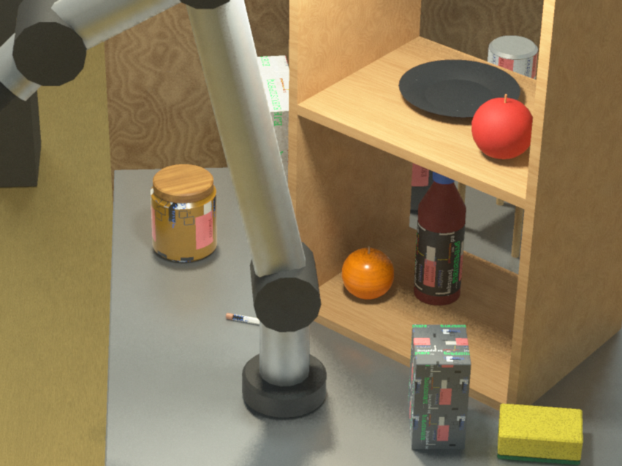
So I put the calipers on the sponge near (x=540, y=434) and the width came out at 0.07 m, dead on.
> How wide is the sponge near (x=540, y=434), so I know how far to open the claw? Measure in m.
0.07 m
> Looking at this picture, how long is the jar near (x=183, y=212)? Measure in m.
0.14 m
